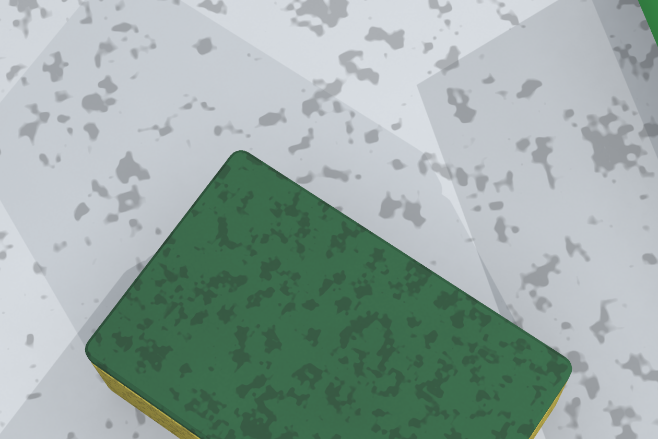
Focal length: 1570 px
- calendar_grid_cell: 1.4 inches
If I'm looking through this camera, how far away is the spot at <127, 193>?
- about 18.5 inches
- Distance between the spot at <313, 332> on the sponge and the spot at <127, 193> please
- about 3.5 inches
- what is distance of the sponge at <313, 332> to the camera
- about 16.3 inches
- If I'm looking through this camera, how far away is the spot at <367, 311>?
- about 16.4 inches
